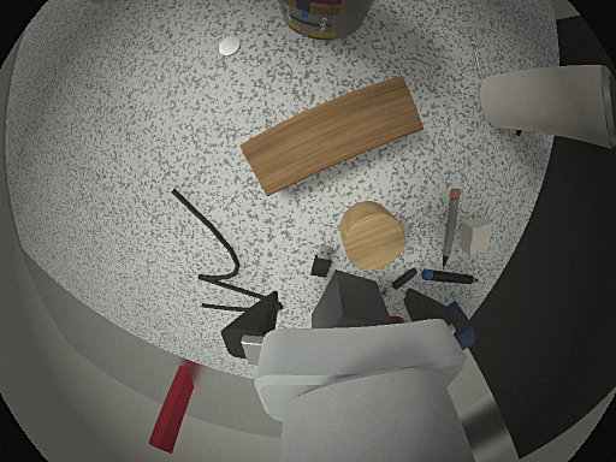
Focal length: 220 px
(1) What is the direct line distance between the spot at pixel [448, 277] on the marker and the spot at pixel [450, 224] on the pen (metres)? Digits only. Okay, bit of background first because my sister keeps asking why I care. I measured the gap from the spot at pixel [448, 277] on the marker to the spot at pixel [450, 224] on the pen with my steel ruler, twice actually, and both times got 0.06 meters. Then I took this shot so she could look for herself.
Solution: 0.06
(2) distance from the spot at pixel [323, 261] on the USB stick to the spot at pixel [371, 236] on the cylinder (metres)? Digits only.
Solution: 0.054
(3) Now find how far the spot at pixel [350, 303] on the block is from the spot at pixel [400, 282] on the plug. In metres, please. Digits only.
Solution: 0.068
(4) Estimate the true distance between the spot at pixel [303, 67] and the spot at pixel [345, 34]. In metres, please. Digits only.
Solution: 0.041
